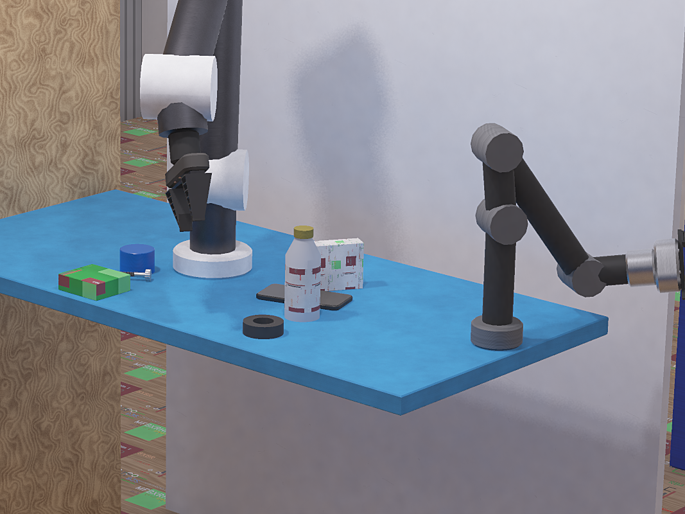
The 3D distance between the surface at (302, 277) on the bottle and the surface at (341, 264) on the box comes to 0.18 m.
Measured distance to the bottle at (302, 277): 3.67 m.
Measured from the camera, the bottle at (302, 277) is 3.67 m away.
